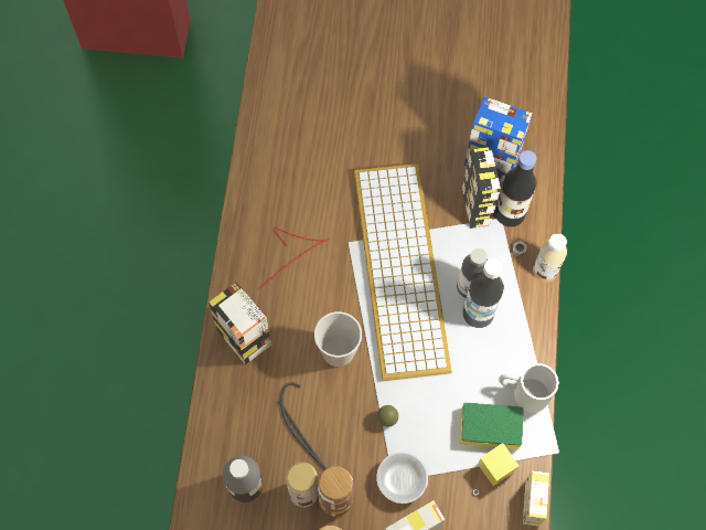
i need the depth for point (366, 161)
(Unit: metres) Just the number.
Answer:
2.25
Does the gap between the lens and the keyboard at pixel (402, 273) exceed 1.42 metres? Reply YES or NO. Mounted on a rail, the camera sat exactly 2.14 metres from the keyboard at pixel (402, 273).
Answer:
YES
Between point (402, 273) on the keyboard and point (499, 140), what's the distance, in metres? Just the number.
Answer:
0.31
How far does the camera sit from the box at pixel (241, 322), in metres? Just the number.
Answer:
1.96
